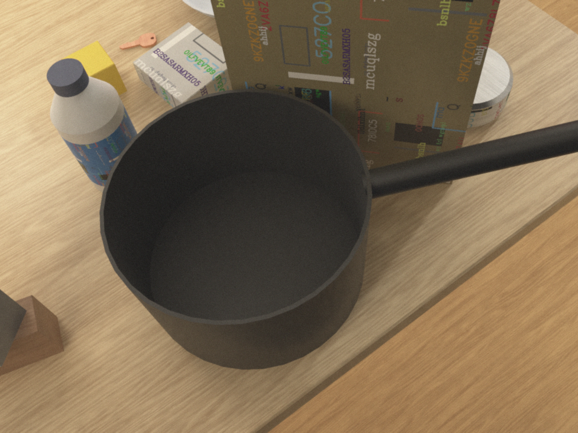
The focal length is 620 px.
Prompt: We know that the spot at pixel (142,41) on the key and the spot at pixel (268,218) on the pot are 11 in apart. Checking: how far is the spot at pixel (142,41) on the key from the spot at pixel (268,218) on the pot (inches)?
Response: 11

